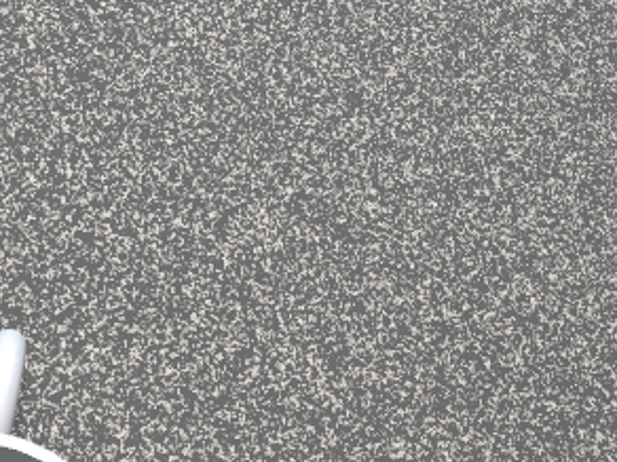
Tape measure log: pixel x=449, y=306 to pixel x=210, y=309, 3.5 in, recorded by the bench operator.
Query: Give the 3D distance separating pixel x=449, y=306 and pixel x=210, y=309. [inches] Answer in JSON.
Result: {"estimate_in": 3.5}
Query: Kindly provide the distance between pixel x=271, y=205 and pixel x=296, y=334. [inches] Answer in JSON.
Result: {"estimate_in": 1.9}
